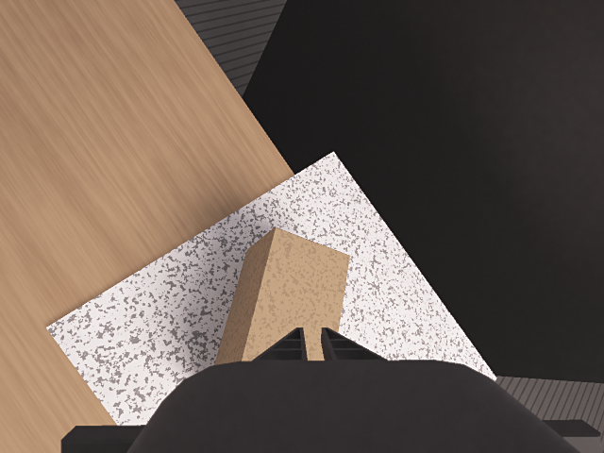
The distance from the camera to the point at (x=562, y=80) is 20 inches.
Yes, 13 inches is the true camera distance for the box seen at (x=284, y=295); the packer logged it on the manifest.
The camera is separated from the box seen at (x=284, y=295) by 13 inches.
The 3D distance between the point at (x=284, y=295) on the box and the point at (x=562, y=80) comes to 20 inches.
